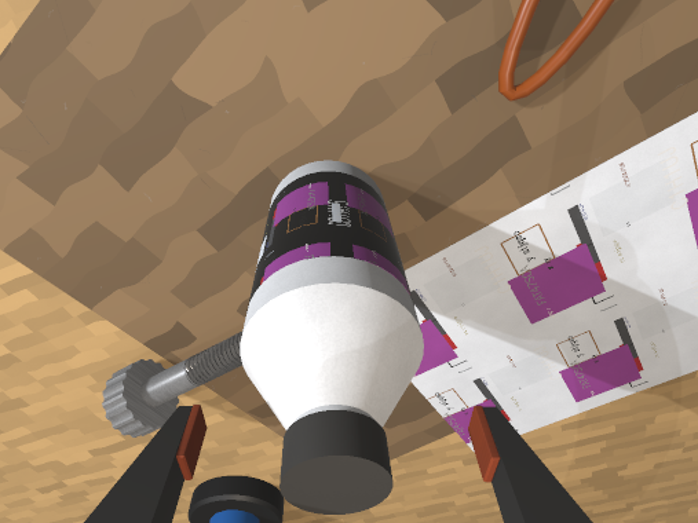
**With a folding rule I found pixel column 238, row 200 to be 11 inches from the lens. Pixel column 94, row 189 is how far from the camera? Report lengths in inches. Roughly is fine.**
It's 11 inches away.

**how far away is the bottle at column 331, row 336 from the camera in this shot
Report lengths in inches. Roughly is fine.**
6 inches.

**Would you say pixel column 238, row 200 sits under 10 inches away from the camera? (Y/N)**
N

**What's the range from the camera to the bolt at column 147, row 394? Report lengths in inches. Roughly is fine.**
13 inches from the camera.

